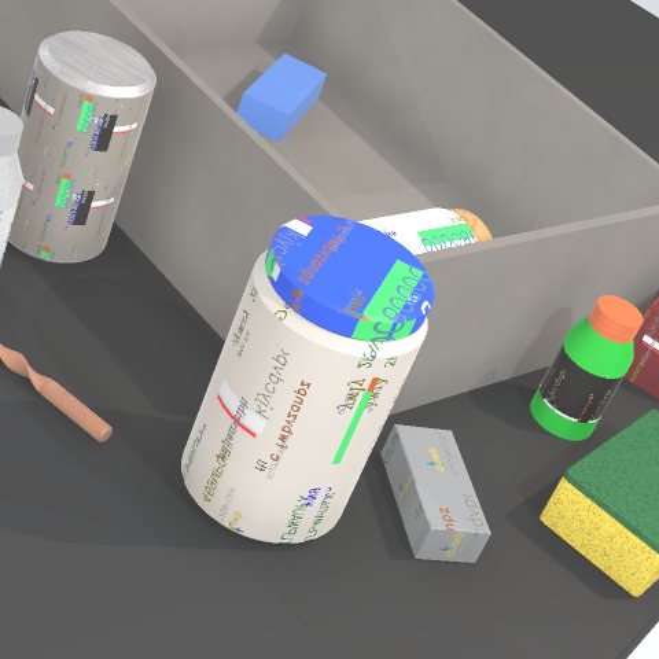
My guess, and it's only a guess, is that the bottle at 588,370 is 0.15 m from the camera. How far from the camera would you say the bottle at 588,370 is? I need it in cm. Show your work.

Physical size: about 4.2 cm
Opposite edges: (559, 350), (619, 384)
Size in pixels = sqrt((619 - 559)^2 + (384 - 350)^2) = 69 px
Focal length: about 1510 px
Depth = focal length * physical size / size in pixels = 1510 * 4.2 / 69 = 91.9 cm
